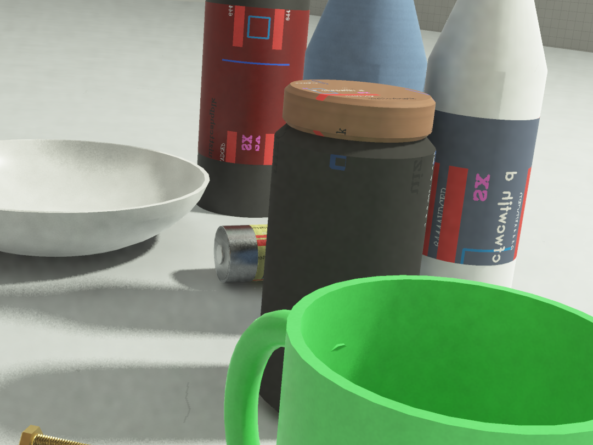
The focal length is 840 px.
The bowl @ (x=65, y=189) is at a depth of 60.3 centimetres.
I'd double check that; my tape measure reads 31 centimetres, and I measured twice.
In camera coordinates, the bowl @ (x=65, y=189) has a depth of 31 centimetres.
